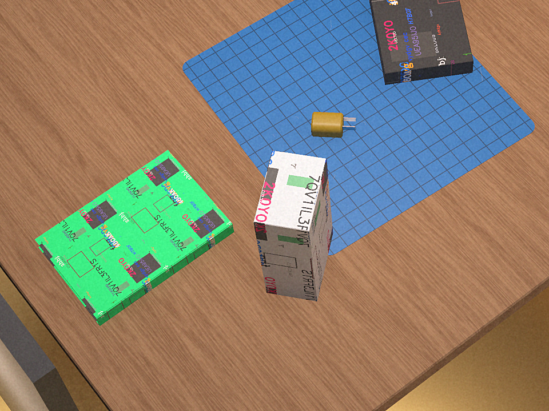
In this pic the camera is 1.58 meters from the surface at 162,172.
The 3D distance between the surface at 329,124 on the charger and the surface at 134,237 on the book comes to 0.25 meters.
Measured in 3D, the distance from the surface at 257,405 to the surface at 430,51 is 0.46 meters.
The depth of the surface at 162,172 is 1.58 meters.
